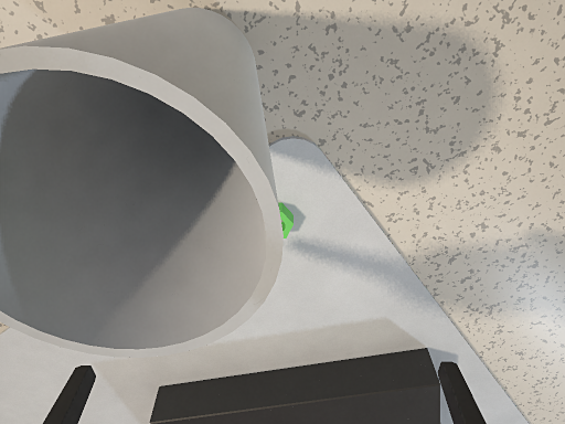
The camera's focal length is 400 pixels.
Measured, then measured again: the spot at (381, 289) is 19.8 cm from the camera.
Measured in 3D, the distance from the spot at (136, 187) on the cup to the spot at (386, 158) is 9.6 cm.
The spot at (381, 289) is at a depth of 19.8 cm.
